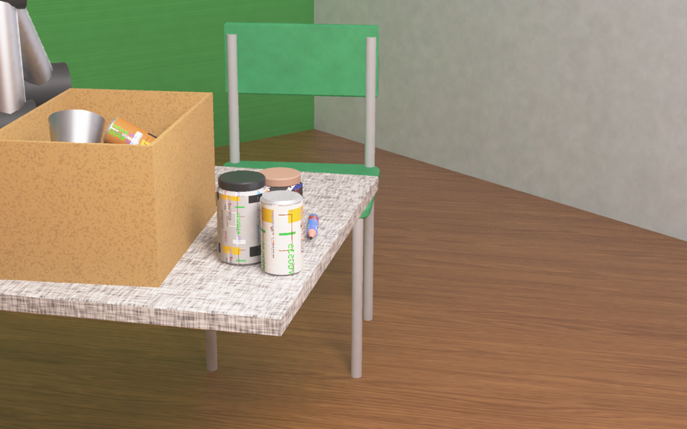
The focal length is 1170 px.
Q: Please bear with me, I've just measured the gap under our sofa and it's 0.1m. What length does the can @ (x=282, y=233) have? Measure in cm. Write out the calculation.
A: Depth ≈ 181.0 cm
Edge pixels: (281, 190), (281, 276)
Apparent span = 276 - 190 = 86 px
Physical span = depth × apparent span / focal length = 181.0 × 86 / 1170 = 13.3 cm
